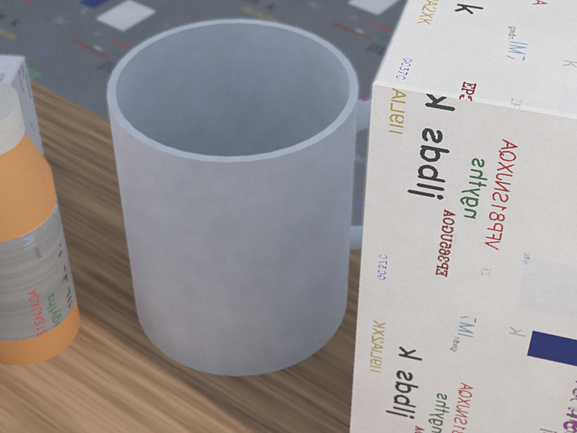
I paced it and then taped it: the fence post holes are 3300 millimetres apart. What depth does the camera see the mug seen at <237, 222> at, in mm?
359 millimetres.
